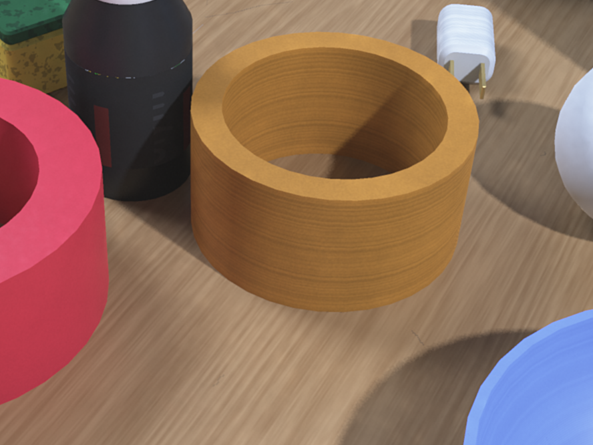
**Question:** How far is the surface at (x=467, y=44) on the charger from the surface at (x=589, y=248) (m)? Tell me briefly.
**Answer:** approx 0.11 metres

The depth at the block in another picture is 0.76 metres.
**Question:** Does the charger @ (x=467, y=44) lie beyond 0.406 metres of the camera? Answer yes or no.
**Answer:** Yes.

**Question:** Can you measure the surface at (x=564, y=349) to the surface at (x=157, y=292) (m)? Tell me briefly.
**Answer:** 0.136 metres

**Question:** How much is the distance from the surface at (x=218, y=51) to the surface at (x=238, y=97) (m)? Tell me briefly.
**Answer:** Just about 0.096 metres.

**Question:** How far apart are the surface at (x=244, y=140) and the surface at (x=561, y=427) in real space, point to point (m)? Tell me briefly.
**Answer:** Straight line: 0.161 metres.

